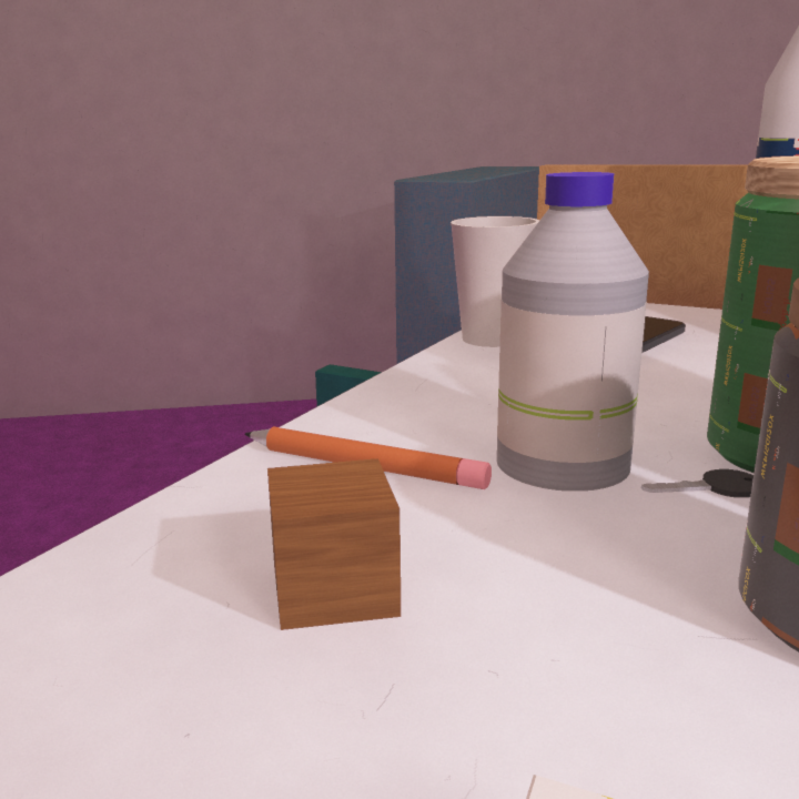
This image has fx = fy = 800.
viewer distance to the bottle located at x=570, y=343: 35.9 cm
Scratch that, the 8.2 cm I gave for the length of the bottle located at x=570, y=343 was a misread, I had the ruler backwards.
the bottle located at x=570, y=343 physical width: 6.5 cm
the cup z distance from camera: 60.2 cm
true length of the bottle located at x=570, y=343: 14.7 cm
